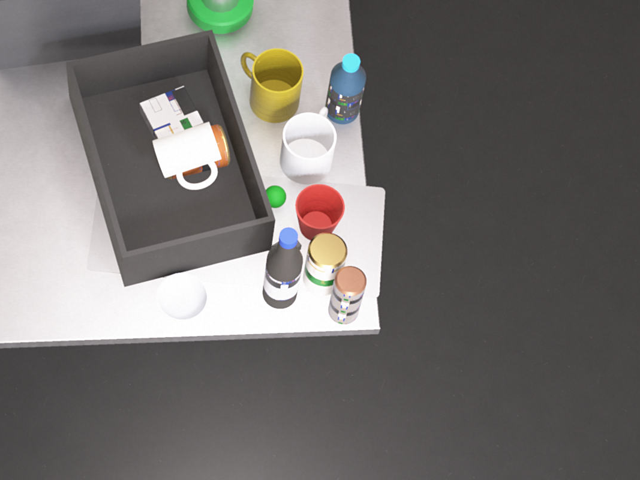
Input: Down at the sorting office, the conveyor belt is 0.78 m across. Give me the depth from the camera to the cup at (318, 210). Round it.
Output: ~2.9 m
